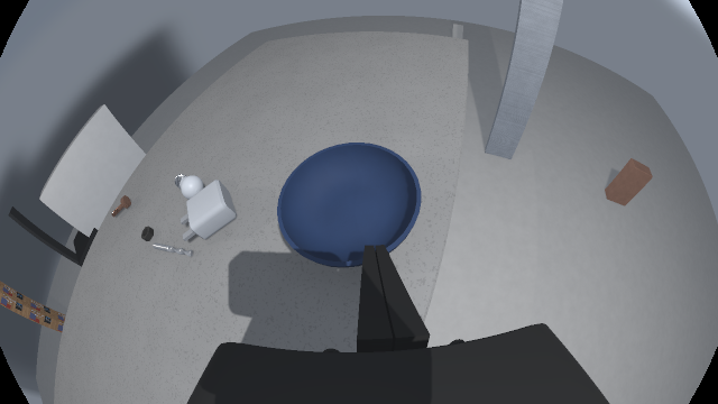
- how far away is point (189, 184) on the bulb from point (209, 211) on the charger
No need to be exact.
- roughly 6 centimeters
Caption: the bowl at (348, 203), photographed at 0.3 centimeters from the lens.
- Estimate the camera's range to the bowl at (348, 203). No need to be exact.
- 0.3 centimeters can't be right. It looks like about 19 centimeters.
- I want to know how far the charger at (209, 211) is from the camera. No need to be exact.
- roughly 18 centimeters
